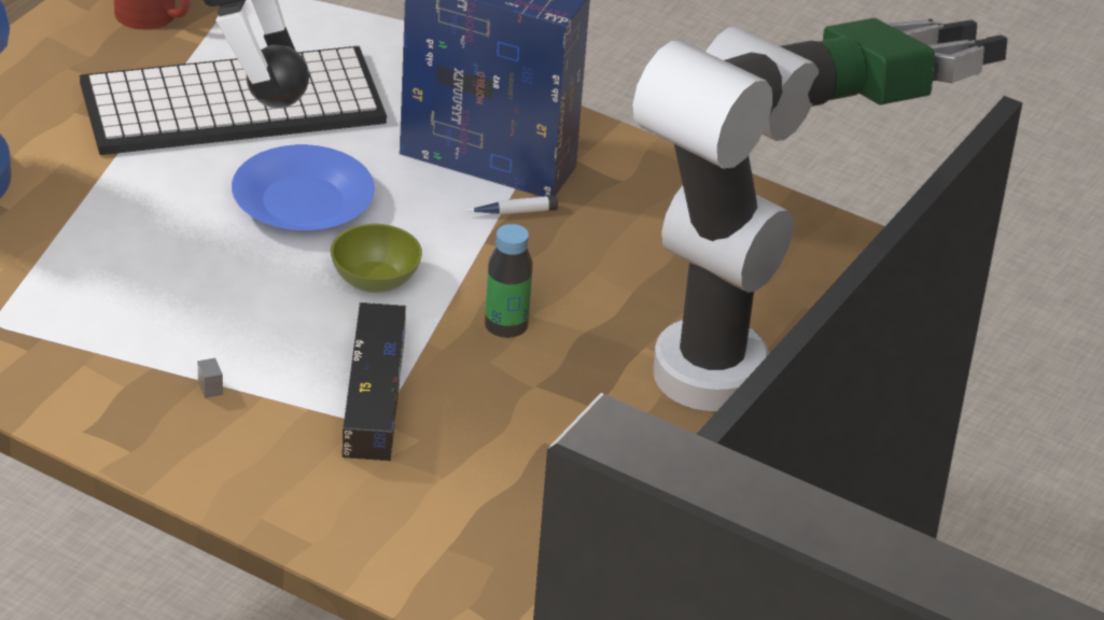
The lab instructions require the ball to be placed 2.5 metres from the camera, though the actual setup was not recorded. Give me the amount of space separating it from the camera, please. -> About 2.77 metres
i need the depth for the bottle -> About 2.95 metres
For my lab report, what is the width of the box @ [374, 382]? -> About 0.05 metres
